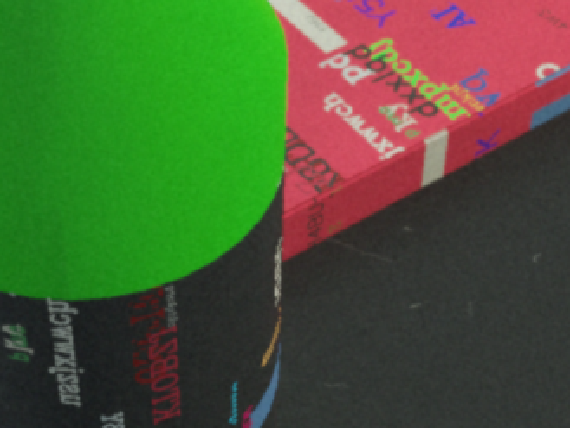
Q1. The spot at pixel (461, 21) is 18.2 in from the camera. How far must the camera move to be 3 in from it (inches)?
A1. 15.2

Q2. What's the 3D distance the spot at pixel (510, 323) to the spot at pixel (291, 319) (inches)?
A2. 2.2

